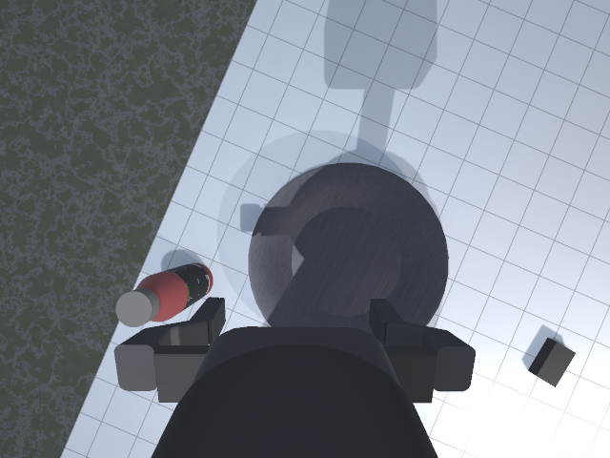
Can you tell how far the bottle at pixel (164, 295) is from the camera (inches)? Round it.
It's 11 in away.

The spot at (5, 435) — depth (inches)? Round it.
Around 51 in.

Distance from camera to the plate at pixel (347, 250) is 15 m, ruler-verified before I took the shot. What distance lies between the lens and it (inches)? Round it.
Roughly 15 in. The 15 m figure must have the wrong number or unit.

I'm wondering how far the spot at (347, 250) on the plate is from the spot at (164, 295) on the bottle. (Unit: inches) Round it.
Around 9 in, point to point.

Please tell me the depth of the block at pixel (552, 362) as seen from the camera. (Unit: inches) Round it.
Looks like 15 in.

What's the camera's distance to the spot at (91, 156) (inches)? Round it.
Approximately 51 in.

